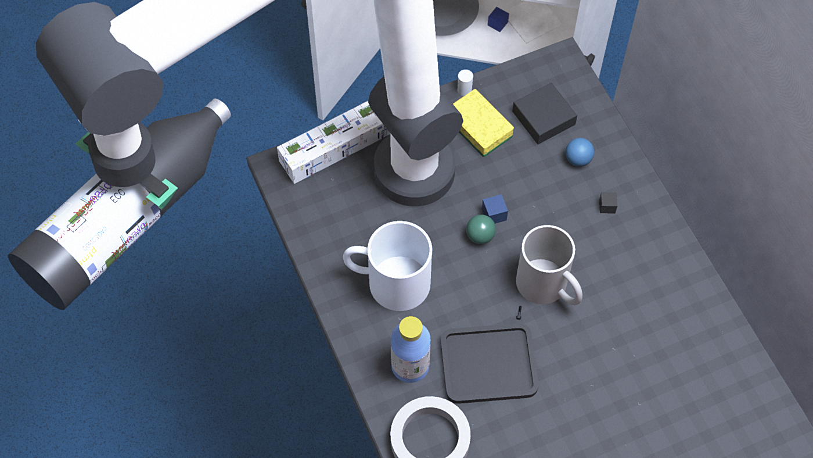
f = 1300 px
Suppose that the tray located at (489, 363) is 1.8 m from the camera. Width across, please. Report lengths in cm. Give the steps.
Depth ≈ 180.0 cm (your figure)
Opposite edges: (443, 367), (535, 359)
Span in the image = √((535 - 443)² + (367 - 359)²) = 92 px
True span = depth · span in the image / focal length = 180.0 · 92 / 1300 = 12.7 cm
